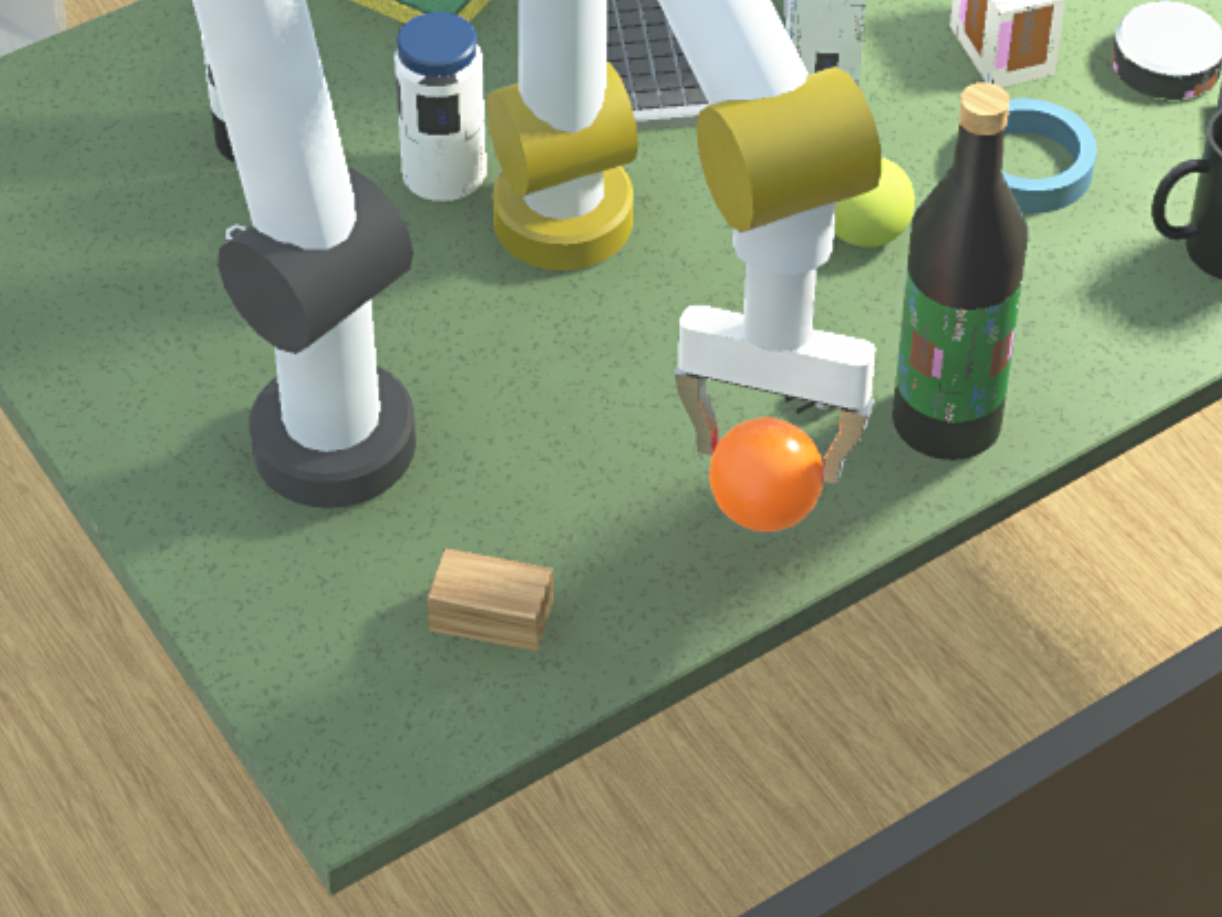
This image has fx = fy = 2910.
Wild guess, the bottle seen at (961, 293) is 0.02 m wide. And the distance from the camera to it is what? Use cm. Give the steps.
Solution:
Real span ≈ 7.3 cm
Opposite edges: (908, 264), (1020, 278)
Span in the image = √((1020 − 908)² + (278 − 264)²) = 113 px
Depth = focal length × real span / span in the image = 2910 × 7.3 / 113 = 188.0 cm
